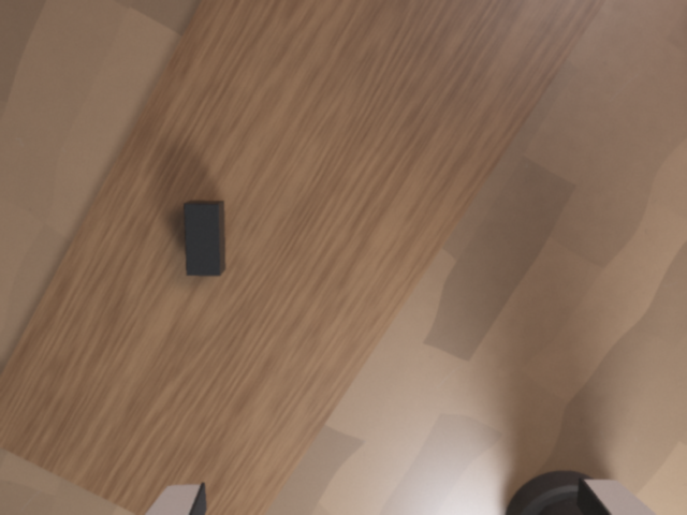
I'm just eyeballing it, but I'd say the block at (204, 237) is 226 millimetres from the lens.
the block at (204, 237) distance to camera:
355 millimetres
